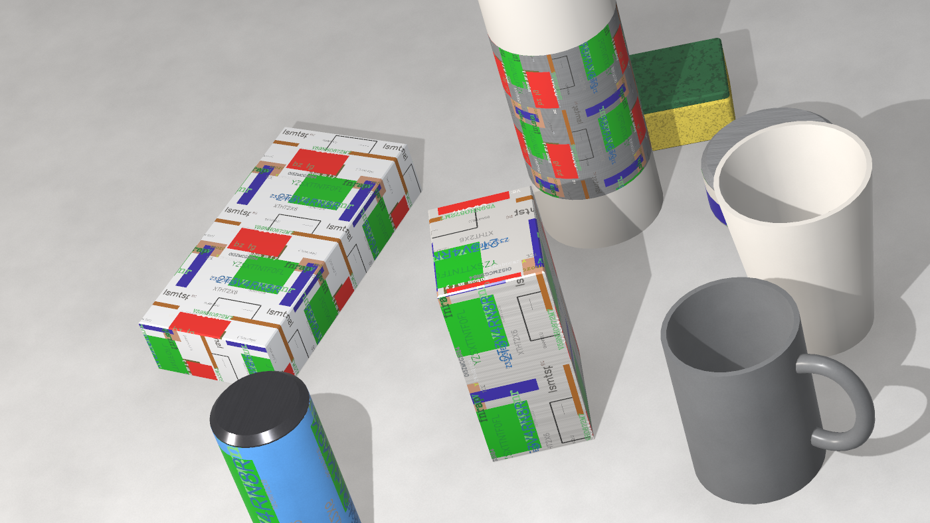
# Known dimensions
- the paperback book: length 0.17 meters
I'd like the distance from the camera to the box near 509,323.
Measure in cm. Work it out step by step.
Actual size ≈ 14.7 cm
Edges: (472, 200), (544, 449)
Apparent size = √((544 - 472)² + (449 - 200)²) = 259 px
Focal length ≈ 2440 px
Depth = focal length × actual size / apparent size = 2440 × 14.7 / 259 = 138.5 cm
